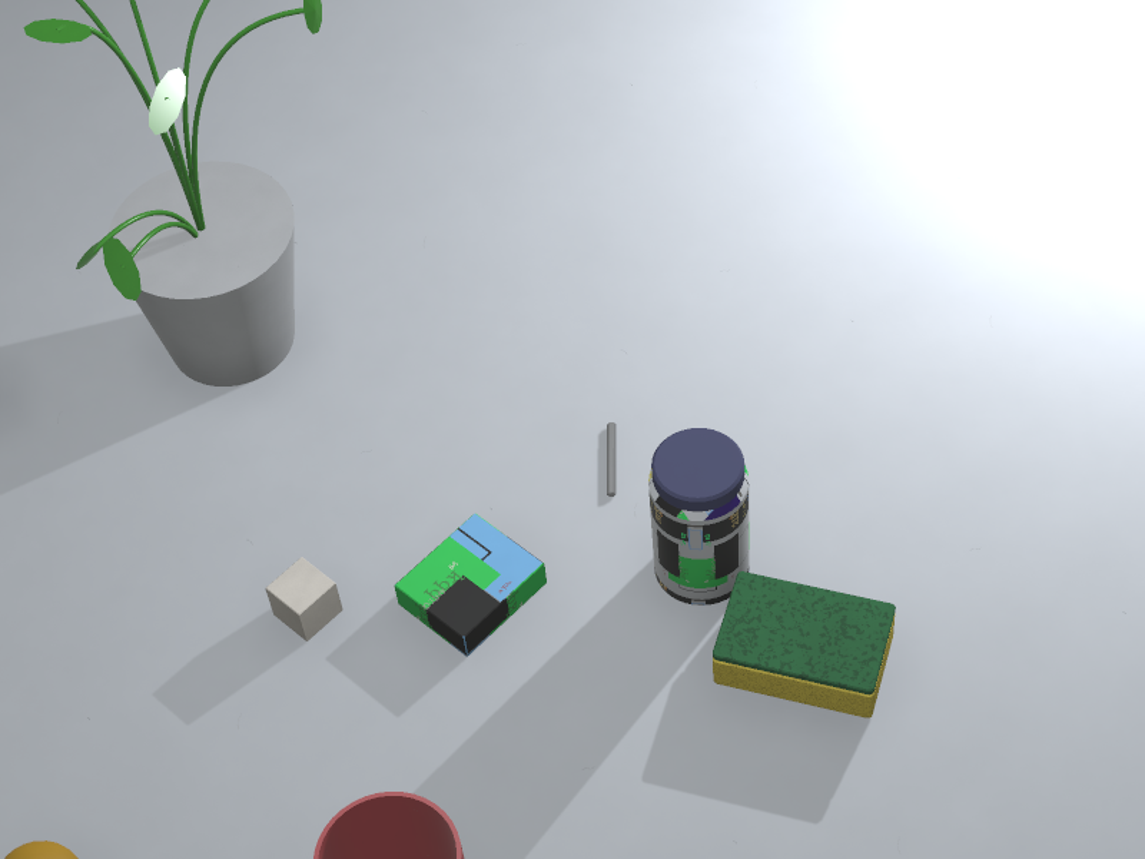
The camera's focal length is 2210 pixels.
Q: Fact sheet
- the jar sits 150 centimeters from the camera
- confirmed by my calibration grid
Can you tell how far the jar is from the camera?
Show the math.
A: Distance from the camera = 150.0 cm (given)
There's nothing to calculate: the depth is 150.0 cm.
